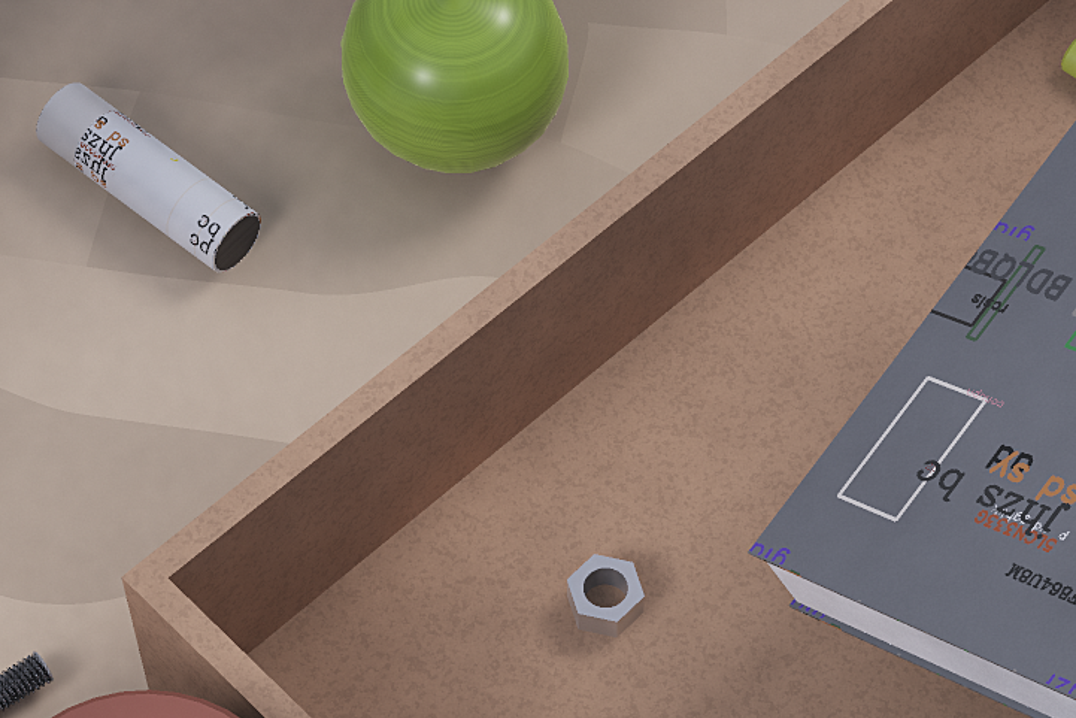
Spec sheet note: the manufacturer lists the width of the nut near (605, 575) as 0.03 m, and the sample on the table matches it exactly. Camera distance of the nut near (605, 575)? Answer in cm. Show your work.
Physical size: about 3.0 cm (given)
Endpoints: (567, 587), (643, 604)
Size in the image = sqrt((643 - 567)^2 + (604 - 587)^2) = 78 px
Focal length: about 3580 px
Depth = focal length * physical size / size in the image = 3580 * 3.0 / 78 = 137.7 cm
